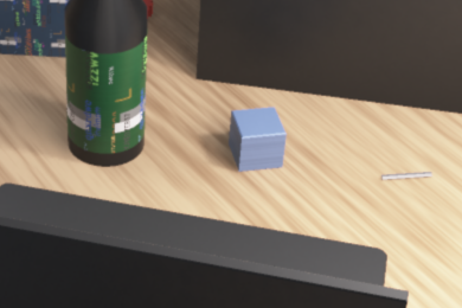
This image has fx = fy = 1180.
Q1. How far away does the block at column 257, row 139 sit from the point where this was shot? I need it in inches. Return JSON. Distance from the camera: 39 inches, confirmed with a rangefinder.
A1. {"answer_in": 39}

